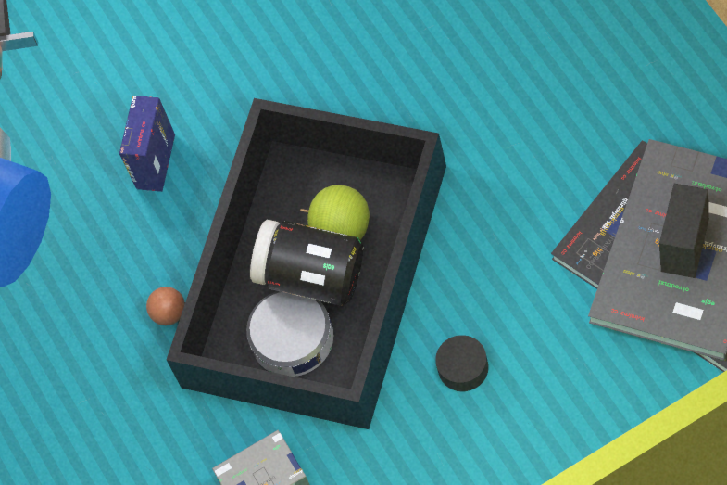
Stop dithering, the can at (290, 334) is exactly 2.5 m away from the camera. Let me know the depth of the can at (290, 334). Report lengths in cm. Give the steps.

Depth ≈ 250.0 cm (from the question)
There's nothing to calculate: the depth is 250.0 cm.
